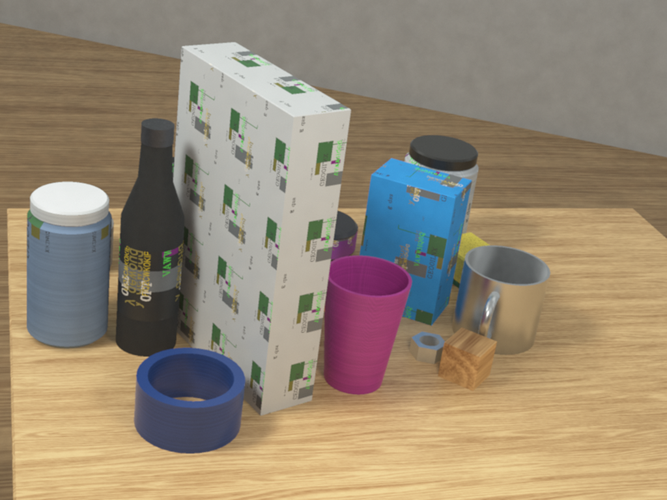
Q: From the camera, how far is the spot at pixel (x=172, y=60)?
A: 158.1 inches
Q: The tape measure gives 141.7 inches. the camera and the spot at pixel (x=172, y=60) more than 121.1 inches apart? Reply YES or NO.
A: YES
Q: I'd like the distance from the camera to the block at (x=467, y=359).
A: 39.3 inches
